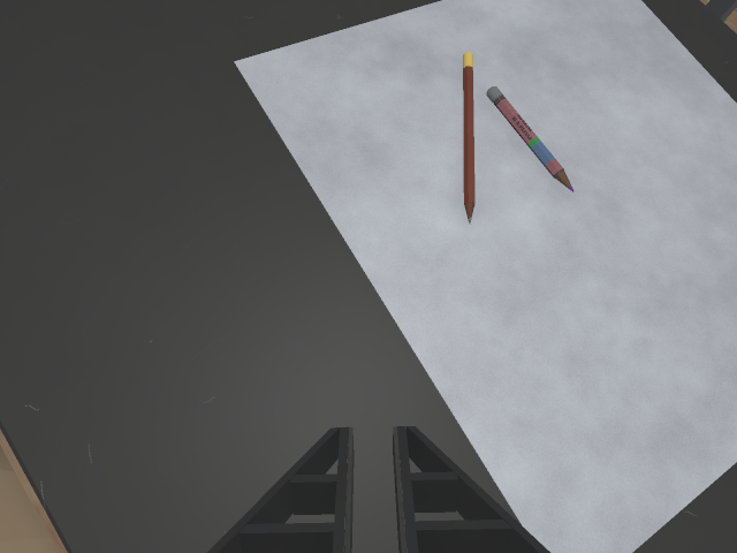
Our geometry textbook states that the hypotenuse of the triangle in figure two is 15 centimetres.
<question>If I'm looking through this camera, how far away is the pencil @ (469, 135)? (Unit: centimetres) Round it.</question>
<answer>The depth is 35 centimetres.</answer>
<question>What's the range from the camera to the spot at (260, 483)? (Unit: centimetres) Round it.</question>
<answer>26 centimetres from the camera.</answer>
